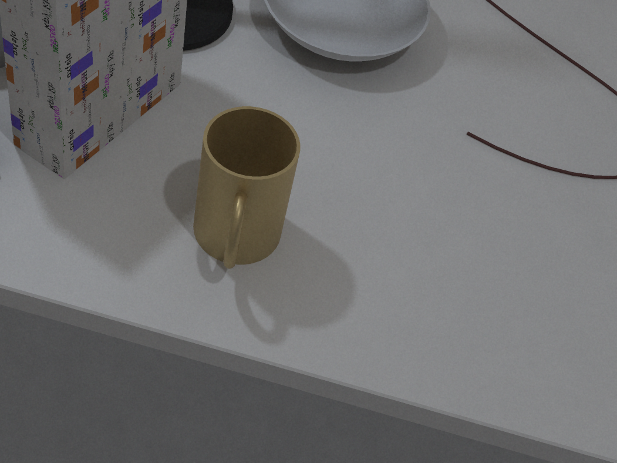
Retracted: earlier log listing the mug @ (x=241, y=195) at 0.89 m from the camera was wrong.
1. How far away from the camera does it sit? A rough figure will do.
0.8 m
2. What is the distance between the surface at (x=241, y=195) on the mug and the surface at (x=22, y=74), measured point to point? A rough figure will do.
0.21 m
